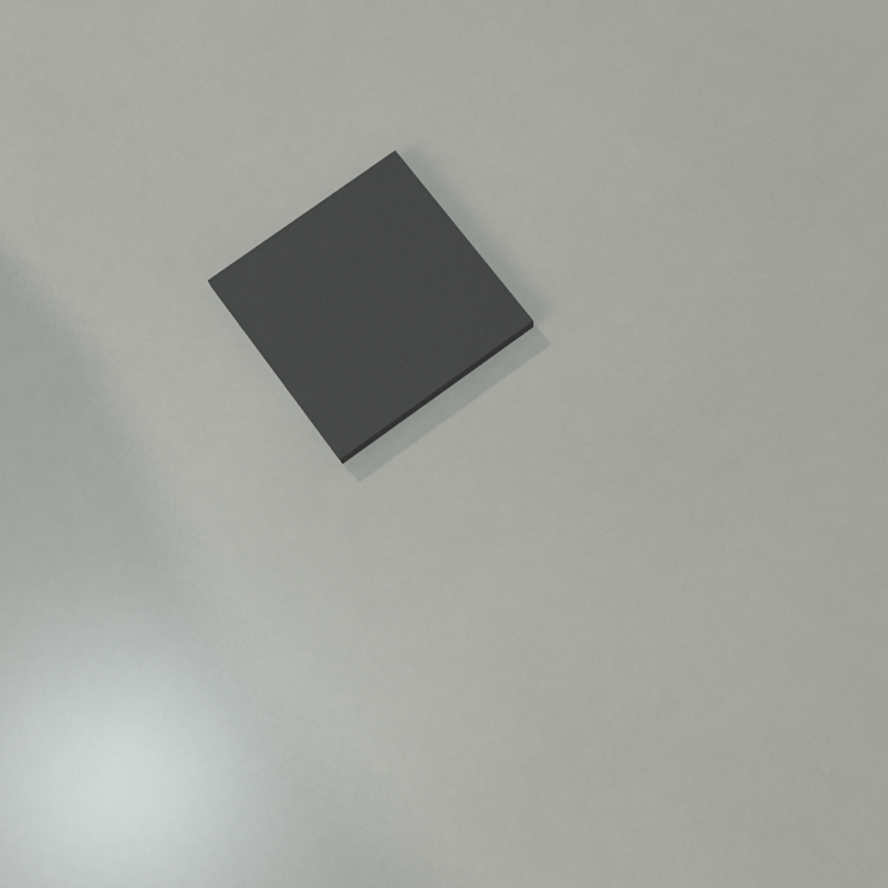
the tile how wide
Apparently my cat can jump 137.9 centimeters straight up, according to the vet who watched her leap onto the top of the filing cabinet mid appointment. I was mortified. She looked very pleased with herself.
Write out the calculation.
Depth ≈ 29.9 cm
Endpoints: (275, 372), (464, 236)
Size in pixels = √((464 - 275)² + (372 - 236)²) = 233 px
Focal length ≈ 1510 px
Actual size = depth · size in pixels / focal length = 29.9 · 233 / 1510 = 4.6 cm
